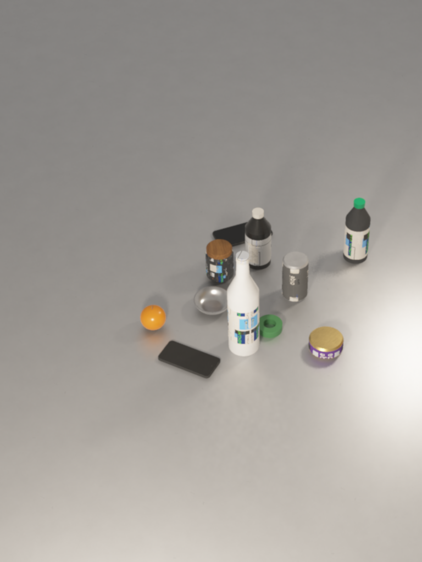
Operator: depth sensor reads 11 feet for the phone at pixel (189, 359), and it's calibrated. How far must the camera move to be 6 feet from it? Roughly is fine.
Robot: Going by the figure you gave, it's 5 feet.
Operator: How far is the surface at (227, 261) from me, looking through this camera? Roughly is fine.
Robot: The camera is 12 feet from the surface at (227, 261).
